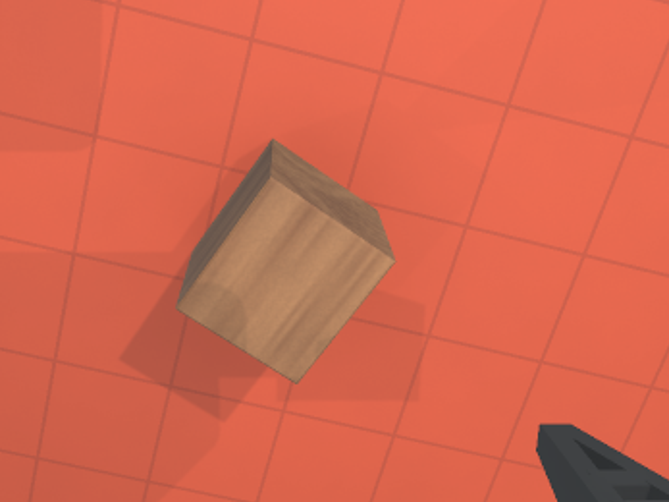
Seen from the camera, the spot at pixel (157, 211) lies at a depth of 0.22 metres.
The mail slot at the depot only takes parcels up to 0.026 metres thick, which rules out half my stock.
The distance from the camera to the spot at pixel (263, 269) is 0.18 metres.
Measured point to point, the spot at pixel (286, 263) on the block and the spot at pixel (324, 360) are 0.06 metres apart.
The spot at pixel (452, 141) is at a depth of 0.22 metres.
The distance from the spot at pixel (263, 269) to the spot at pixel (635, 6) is 0.12 metres.
